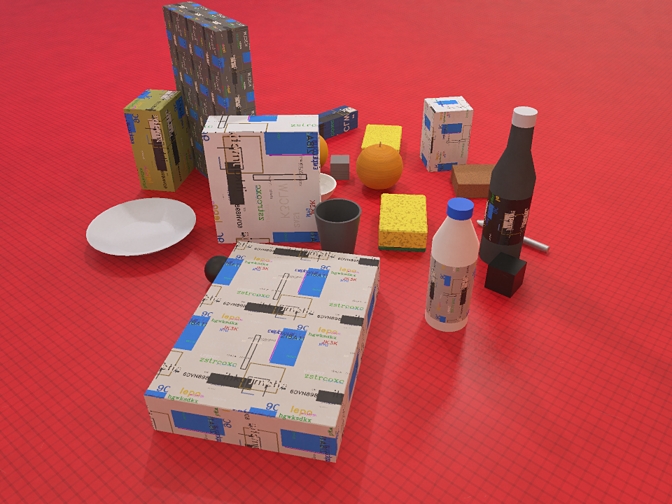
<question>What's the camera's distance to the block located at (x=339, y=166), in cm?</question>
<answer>108.5 cm.</answer>
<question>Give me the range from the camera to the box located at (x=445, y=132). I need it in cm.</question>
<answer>107.8 cm.</answer>
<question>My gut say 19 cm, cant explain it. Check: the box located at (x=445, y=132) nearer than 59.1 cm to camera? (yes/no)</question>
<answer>No.</answer>
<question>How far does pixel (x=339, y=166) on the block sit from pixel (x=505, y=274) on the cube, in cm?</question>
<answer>40.4 cm.</answer>
